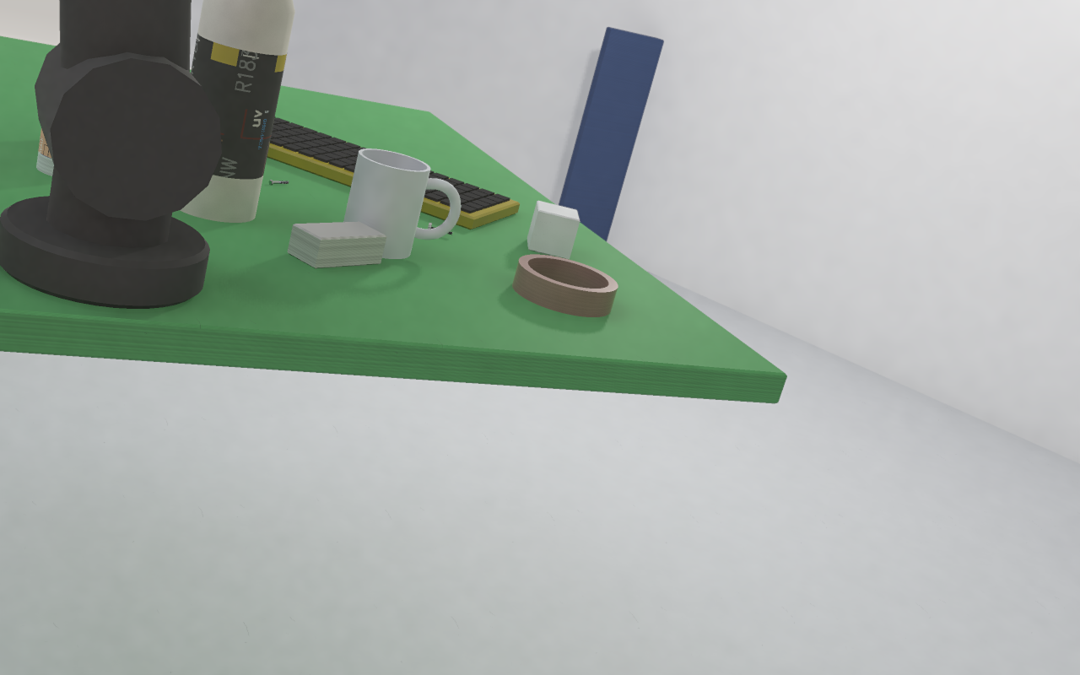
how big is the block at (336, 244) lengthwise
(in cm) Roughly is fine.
8

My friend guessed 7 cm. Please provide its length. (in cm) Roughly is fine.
8

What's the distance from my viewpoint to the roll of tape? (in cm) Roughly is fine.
112

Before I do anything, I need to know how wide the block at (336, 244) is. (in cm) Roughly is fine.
4

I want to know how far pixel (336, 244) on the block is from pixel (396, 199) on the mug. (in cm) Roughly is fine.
8

